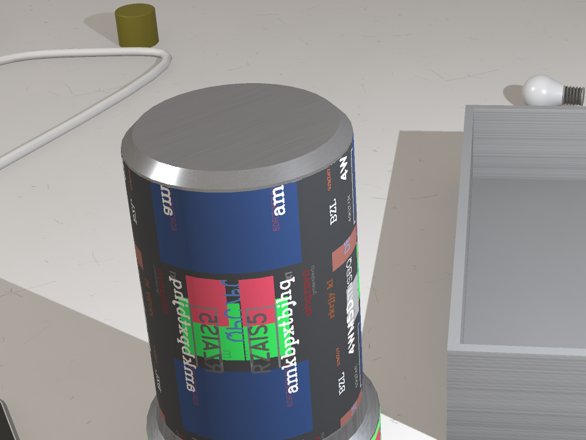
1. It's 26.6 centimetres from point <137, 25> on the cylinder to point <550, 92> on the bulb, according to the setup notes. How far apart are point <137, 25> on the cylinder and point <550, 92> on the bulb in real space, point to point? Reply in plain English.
26.6 centimetres
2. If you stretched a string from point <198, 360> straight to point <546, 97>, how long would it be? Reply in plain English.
I get 33.9 centimetres.
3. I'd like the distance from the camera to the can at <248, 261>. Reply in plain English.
31 centimetres.
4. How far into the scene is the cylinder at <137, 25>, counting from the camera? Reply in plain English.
It's 73 centimetres away.
